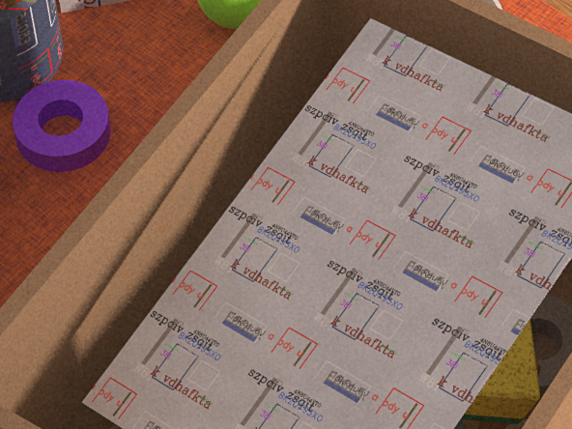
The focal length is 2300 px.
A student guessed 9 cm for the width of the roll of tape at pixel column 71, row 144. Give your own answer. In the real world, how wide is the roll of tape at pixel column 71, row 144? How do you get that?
Distance ≈ 163.0 cm
Endpoints: (15, 135), (108, 116)
Span in the image = √((108 − 15)² + (135 − 116)²) = 95 px
Actual span = distance × span in the image / focal length = 163.0 × 95 / 2300 = 6.7 cm
